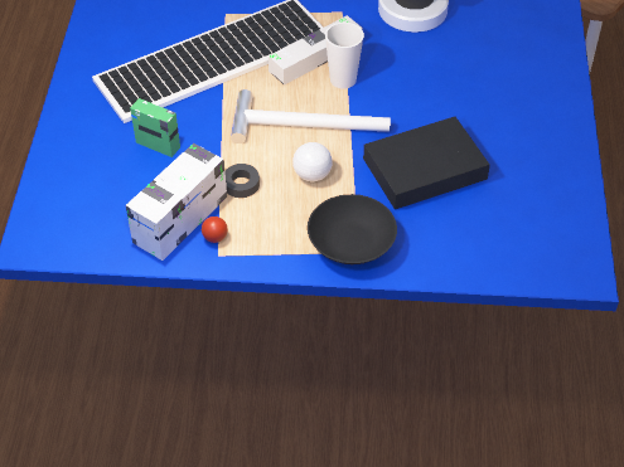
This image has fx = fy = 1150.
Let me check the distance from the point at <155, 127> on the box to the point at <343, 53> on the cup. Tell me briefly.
About 0.36 metres apart.
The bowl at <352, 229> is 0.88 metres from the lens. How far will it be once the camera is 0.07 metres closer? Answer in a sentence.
It works out to 0.81 metres.
